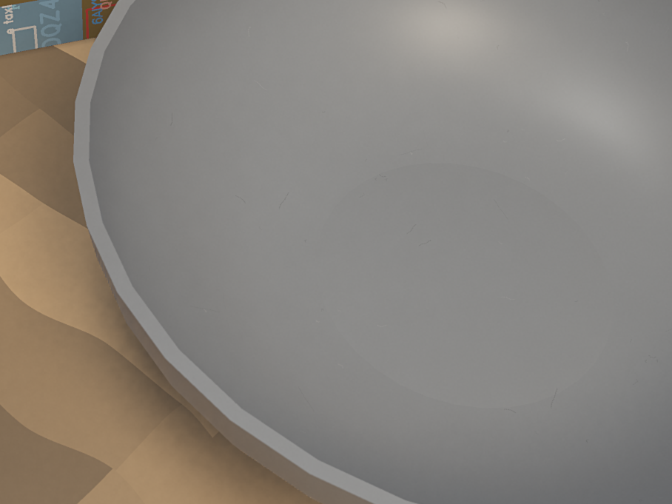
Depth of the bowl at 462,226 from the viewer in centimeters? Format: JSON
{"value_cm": 29.2}
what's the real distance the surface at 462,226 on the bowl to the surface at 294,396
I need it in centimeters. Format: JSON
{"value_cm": 7.3}
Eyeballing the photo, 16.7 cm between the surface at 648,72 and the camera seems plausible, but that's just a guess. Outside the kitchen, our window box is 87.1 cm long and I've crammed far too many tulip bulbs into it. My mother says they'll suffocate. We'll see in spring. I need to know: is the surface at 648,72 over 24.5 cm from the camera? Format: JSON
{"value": true}
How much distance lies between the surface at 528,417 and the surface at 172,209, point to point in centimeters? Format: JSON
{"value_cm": 9.5}
